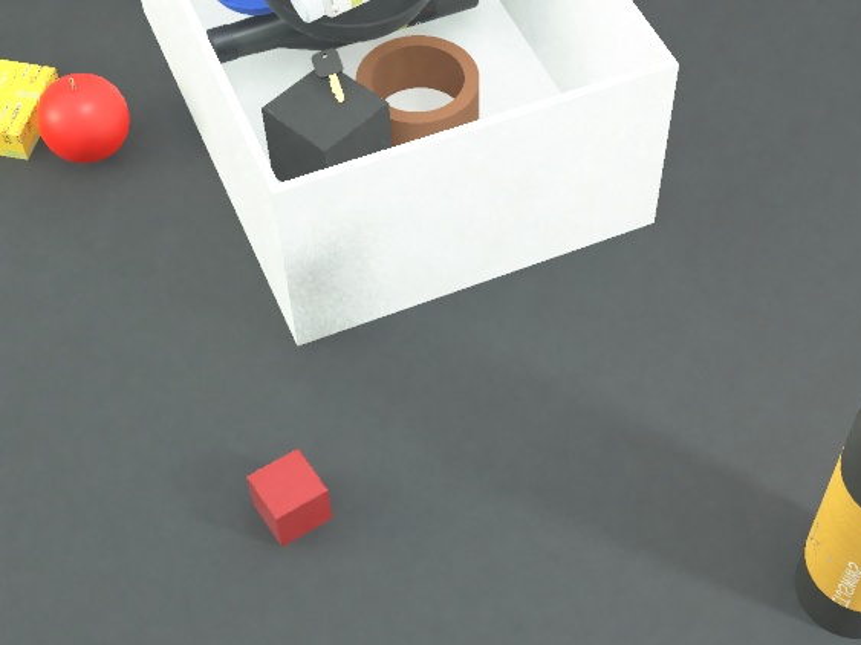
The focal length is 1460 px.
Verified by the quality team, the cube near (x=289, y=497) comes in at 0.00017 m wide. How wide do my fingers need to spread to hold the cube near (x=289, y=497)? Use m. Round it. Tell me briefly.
Roughly 0.04 m. The 0.00017 m figure must have the wrong number or unit.
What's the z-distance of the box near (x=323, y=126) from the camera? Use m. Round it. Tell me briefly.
1.11 m.
